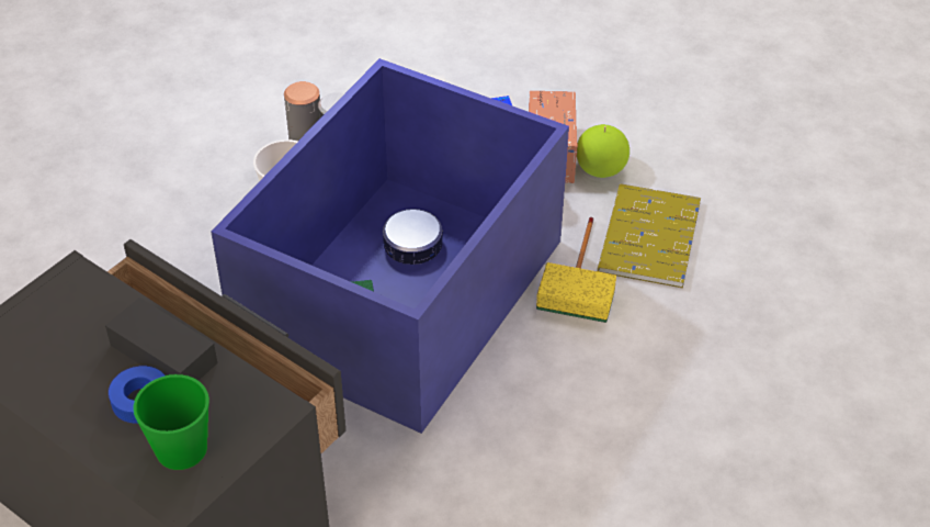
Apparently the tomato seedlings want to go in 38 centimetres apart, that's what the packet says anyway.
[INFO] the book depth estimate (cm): 207
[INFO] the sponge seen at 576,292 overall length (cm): 10
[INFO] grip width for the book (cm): 12
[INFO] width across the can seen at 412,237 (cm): 8
